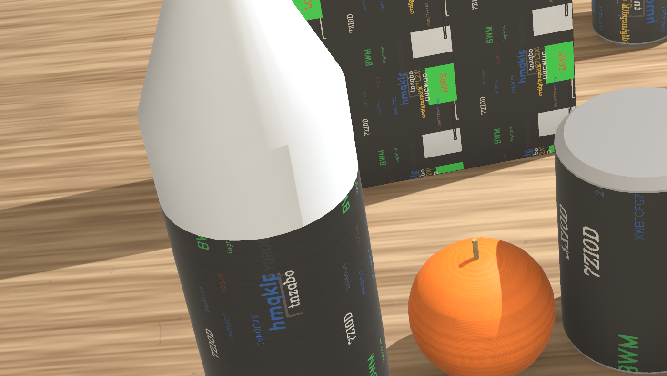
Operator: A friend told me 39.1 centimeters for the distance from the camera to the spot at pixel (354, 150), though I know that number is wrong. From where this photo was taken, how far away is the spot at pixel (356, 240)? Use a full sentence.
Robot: Measured from the camera, the spot at pixel (356, 240) is 50.4 centimeters away.
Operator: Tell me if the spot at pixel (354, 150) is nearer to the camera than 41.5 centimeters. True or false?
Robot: False
